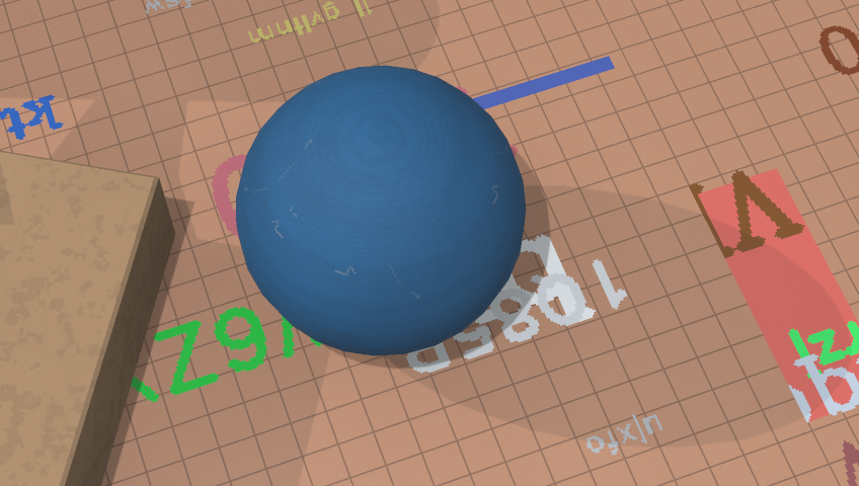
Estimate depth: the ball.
I'd say 32.5cm.
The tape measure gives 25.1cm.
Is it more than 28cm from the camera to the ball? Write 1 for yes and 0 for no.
0
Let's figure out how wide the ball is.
4.5cm wide.
